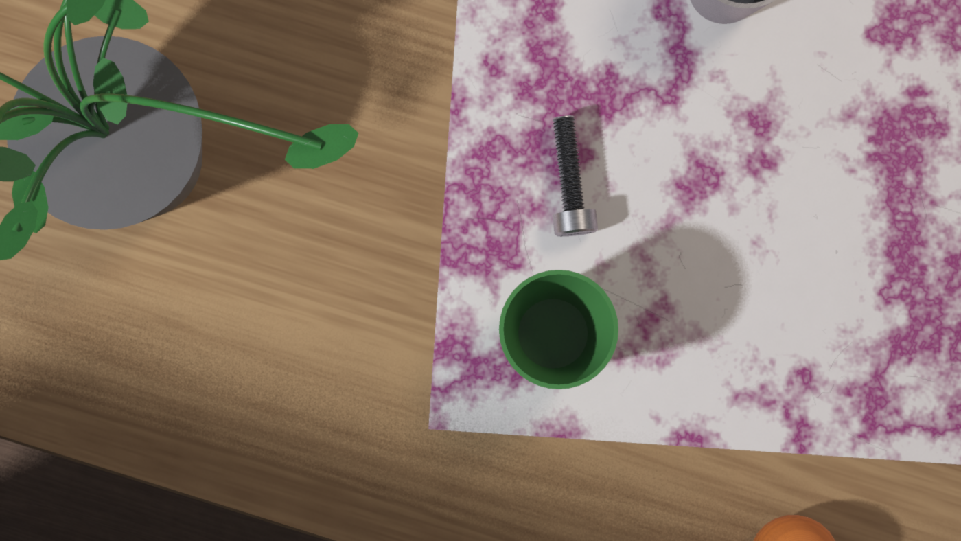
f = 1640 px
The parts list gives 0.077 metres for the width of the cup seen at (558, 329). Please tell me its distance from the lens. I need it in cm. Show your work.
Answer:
Actual span: about 7.7 cm, as given
Edge pixels: (516, 371), (600, 287)
Span in the image = sqrt((600 - 516)^2 + (371 - 287)^2) = 119 px
Distance = focal length * actual span / span in the image = 1640 * 7.7 / 119 = 106.1 cm
